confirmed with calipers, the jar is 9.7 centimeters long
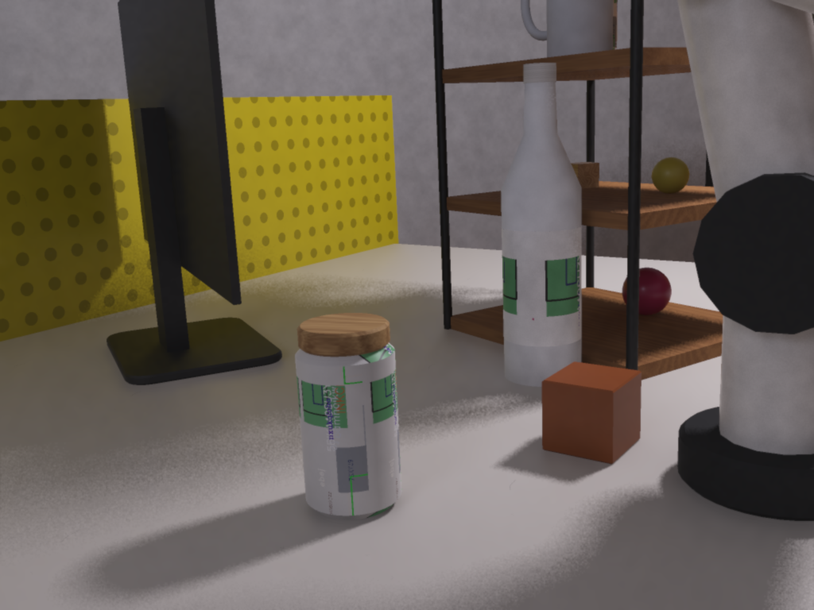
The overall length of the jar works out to 9.7 centimeters.
